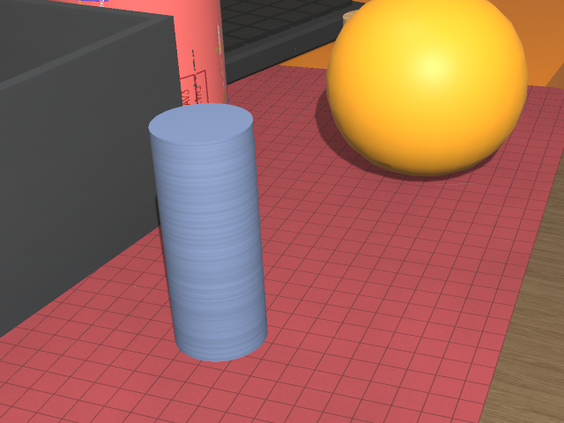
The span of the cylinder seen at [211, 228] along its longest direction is 7 cm.
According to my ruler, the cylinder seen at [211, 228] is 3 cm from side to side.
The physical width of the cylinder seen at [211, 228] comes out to 3 cm.
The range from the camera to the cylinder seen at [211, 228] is 27 cm.
